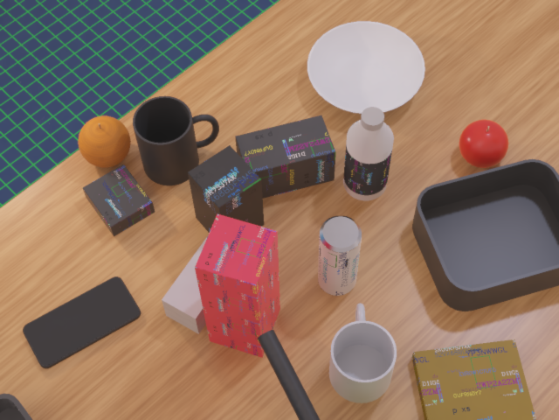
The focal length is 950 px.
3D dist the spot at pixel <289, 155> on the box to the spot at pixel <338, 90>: 7.7 in
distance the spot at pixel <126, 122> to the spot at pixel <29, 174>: 39.9 in
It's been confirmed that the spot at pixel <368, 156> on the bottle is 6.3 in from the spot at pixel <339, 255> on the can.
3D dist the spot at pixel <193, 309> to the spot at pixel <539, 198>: 20.6 in
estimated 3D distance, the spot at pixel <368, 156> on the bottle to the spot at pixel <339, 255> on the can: 6.3 in
